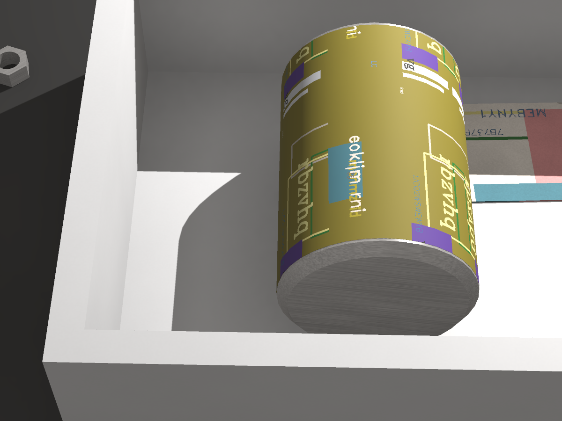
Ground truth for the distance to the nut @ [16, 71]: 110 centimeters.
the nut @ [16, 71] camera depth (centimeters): 110
